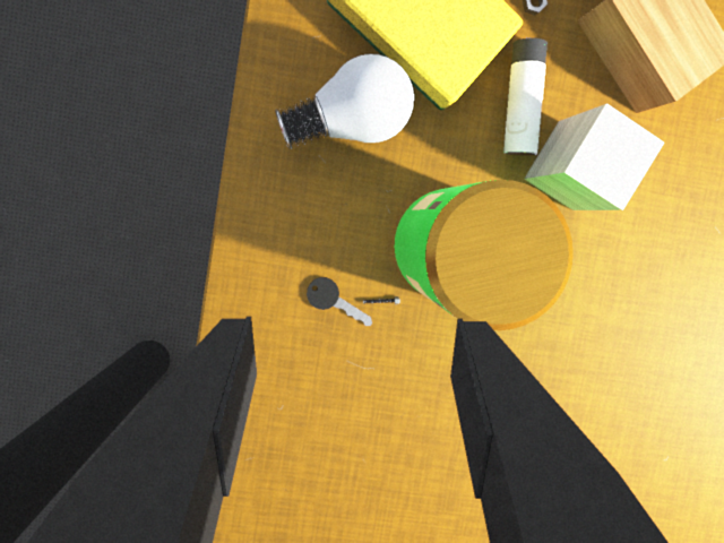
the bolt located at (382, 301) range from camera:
384 mm.
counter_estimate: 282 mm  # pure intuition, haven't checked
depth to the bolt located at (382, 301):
384 mm.
